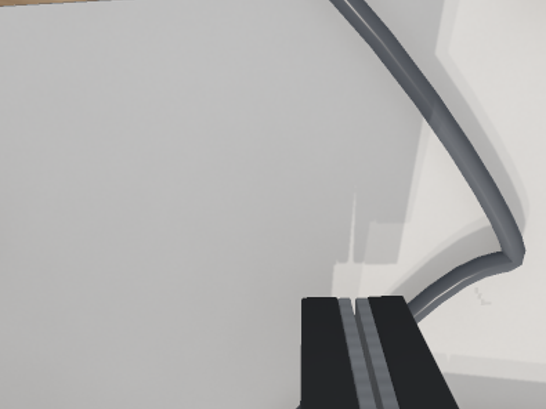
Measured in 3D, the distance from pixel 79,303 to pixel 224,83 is 5.4 cm.
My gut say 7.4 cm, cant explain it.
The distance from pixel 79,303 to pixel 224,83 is 5.4 cm.
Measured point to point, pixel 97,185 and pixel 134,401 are 5.1 cm apart.
